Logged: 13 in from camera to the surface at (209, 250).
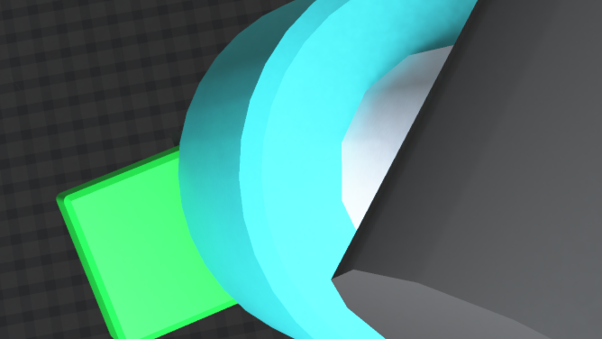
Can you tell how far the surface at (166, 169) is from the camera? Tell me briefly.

Relative to the camera, the surface at (166, 169) sits at a depth of 13.8 in.

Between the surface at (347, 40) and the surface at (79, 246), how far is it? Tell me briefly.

Measured point to point, the surface at (79, 246) and the surface at (347, 40) are 3.9 in apart.

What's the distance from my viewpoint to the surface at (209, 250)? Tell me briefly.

In camera coordinates, the surface at (209, 250) has a depth of 13 in.

